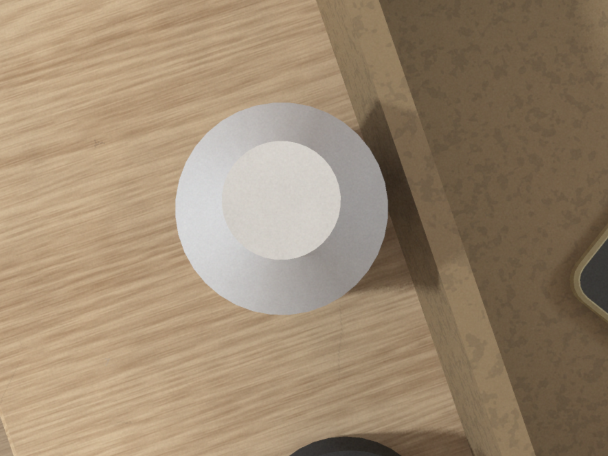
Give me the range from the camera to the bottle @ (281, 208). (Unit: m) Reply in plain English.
The camera sees the bottle @ (281, 208) at a depth of 0.241m.

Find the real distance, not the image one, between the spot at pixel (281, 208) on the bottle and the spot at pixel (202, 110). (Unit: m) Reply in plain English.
In the real scene, the spot at pixel (281, 208) on the bottle and the spot at pixel (202, 110) are separated by 0.149m, point to point.

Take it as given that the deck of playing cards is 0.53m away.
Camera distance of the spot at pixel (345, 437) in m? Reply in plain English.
Along the camera's viewing axis, the spot at pixel (345, 437) is 0.372m out.

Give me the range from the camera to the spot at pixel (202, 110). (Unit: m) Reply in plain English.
Relative to the camera, the spot at pixel (202, 110) sits at a depth of 0.38m.

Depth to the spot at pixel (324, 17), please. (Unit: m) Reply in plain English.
The camera is separated from the spot at pixel (324, 17) by 0.373m.

